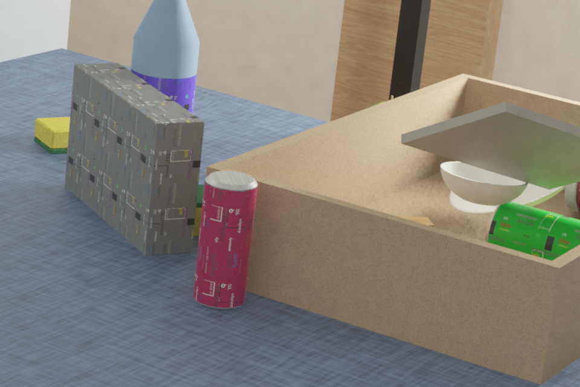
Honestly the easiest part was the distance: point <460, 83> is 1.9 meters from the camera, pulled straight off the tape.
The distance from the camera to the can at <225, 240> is 1.5 meters.
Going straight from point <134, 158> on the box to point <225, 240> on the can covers 0.16 meters.
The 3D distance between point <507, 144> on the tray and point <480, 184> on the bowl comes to 0.07 meters.
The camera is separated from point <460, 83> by 1.9 meters.
